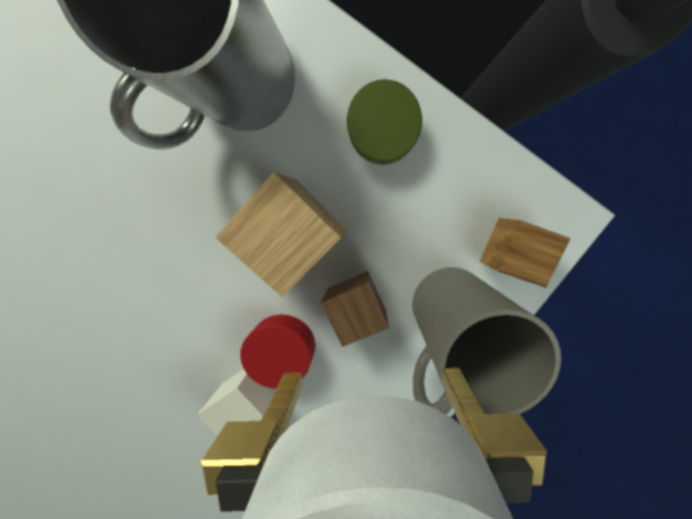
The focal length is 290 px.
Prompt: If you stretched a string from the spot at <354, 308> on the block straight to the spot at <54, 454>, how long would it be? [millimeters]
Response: They're about 374 mm apart.

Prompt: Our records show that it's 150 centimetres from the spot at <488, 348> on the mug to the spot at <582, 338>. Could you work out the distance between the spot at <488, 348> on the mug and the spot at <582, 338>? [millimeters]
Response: Straight line: 1500 mm.

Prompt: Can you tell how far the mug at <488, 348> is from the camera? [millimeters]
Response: Depth: 245 mm.

